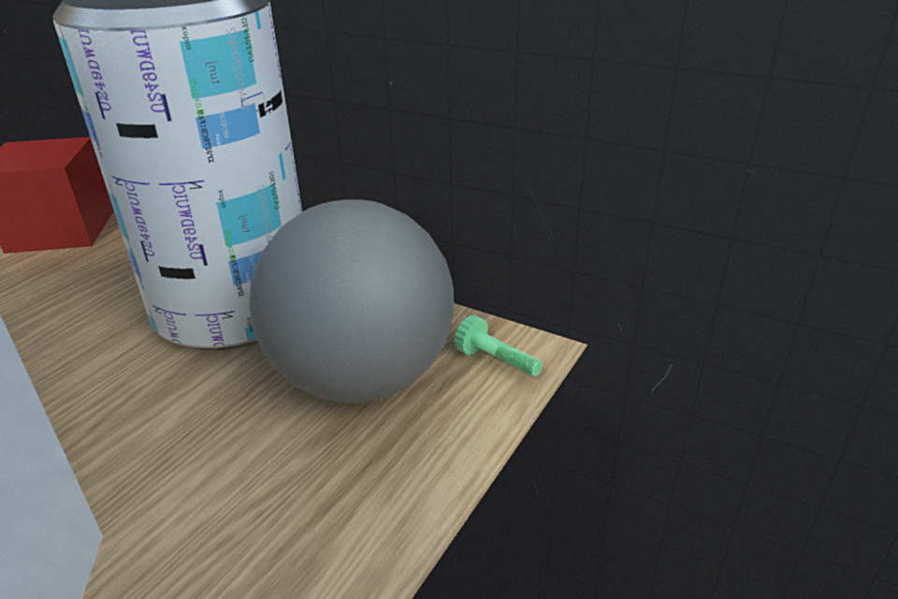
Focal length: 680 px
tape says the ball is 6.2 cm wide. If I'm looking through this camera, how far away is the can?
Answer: 21.5 cm
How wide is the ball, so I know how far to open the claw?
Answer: 6.2 cm
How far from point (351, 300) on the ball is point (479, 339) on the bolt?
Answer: 6.8 cm
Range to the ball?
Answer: 19.4 cm
